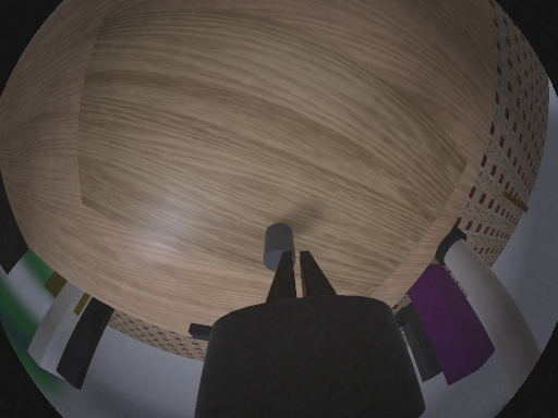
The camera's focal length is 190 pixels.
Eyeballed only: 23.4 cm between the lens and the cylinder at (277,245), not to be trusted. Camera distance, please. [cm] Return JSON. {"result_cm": 20.7}
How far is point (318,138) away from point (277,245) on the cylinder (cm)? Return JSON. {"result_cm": 12.8}
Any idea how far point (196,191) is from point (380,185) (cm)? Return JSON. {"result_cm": 24.1}
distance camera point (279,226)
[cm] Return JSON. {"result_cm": 23.9}
